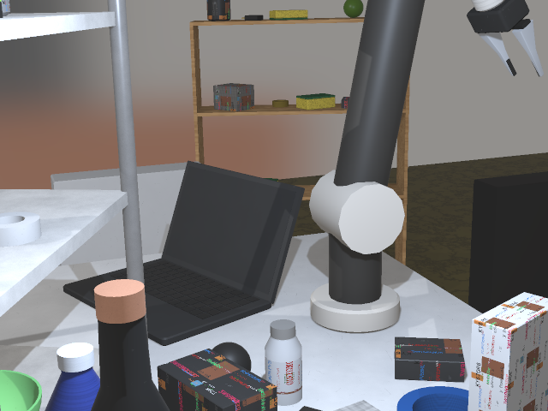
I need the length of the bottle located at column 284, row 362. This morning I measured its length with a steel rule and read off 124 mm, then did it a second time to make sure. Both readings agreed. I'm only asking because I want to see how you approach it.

According to the information above, 124 mm.

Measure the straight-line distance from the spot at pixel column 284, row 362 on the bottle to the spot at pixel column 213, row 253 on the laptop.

546 mm

